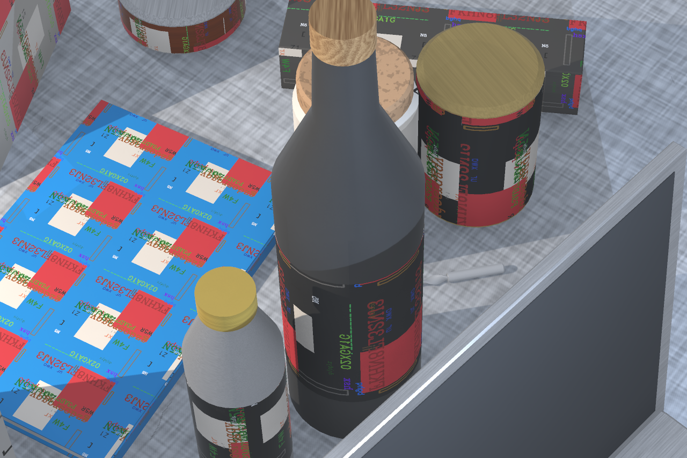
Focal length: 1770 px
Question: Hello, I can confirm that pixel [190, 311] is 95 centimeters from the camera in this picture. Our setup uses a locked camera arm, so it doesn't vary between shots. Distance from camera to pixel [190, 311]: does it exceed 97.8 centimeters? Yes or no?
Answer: no

